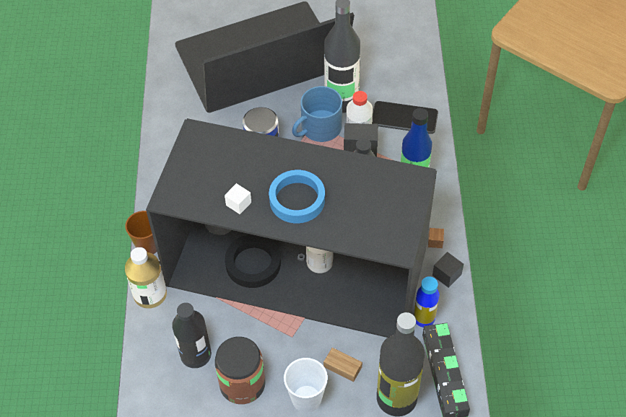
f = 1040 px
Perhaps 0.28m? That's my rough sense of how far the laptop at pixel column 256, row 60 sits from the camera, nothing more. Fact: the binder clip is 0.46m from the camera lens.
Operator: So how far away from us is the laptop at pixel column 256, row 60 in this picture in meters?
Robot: ~2.2 m
